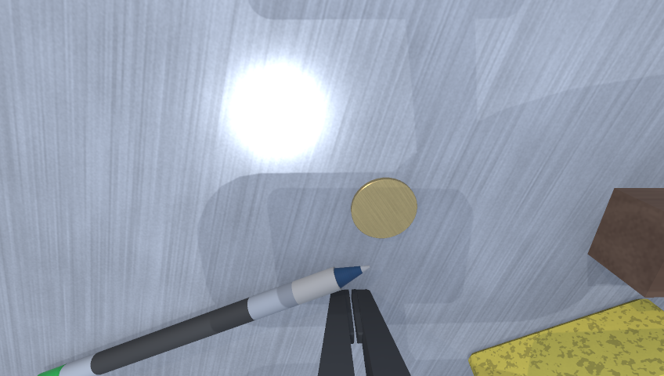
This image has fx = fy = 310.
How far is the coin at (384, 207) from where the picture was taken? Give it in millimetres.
It's 100mm away.
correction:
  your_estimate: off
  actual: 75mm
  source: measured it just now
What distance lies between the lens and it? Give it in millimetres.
You said it's 75mm.
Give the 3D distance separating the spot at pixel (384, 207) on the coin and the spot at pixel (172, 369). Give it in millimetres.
Straight line: 83mm.
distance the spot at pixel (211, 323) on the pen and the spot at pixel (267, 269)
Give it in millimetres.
Straight line: 20mm.
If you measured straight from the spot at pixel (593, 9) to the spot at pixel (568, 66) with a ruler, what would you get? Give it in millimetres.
I get 10mm.
